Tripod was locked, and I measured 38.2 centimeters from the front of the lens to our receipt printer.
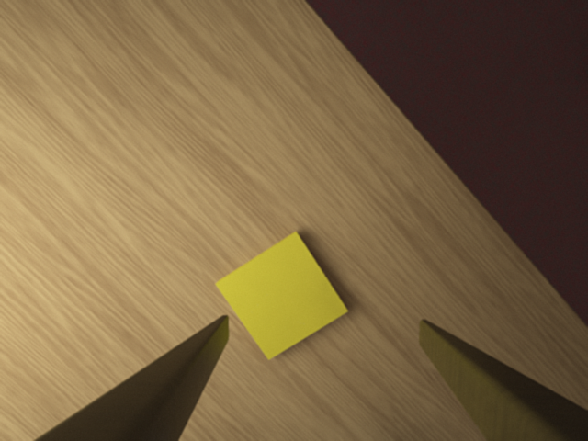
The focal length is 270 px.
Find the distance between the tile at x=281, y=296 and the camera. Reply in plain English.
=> It's roughly 22.1 centimeters from the lens.
